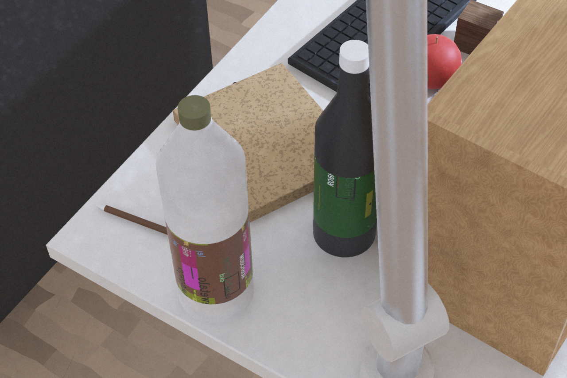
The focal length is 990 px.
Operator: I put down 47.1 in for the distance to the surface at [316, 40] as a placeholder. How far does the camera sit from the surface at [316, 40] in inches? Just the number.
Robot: 54.7
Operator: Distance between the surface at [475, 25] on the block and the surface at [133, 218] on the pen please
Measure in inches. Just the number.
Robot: 20.9
